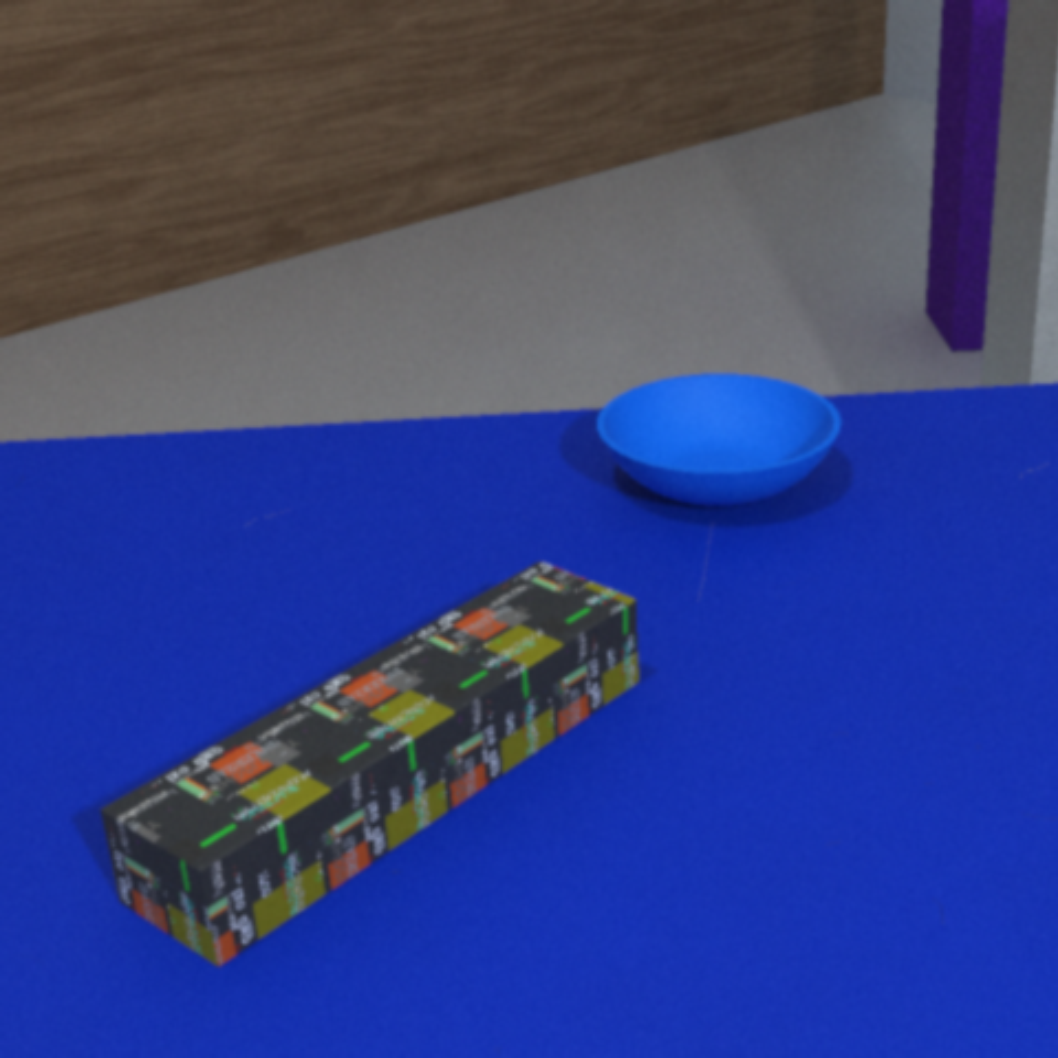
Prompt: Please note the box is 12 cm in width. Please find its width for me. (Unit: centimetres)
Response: 12

